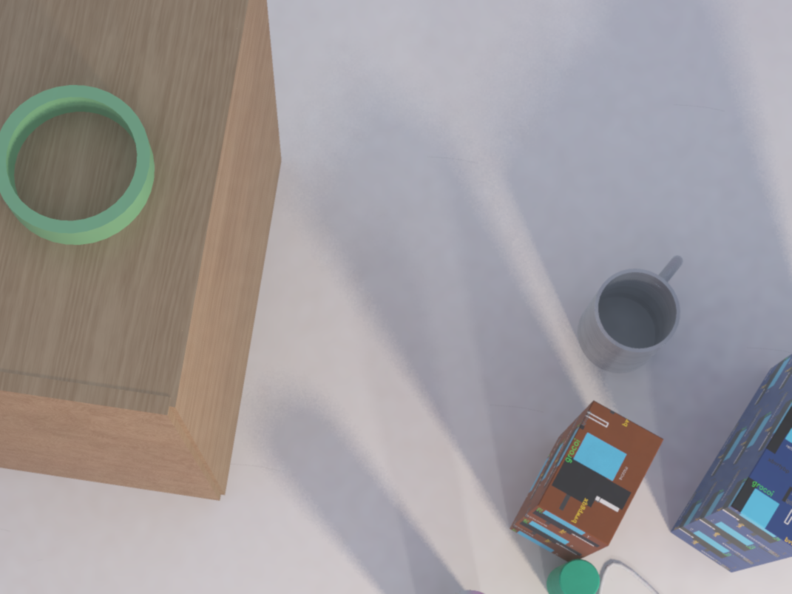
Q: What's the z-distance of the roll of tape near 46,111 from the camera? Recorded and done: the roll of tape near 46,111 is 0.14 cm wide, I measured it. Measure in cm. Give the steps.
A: 0.14 cm can't be right, so I'll go by the picture.
Physical size ≈ 9.0 cm
Edges: (4, 200), (144, 130)
Apparent size = √((144 - 4)² + (200 - 130)²) = 157 px
Focal length ≈ 1530 px
Depth = focal length · physical size / apparent size = 1530 · 9.0 / 157 = 87.7 cm
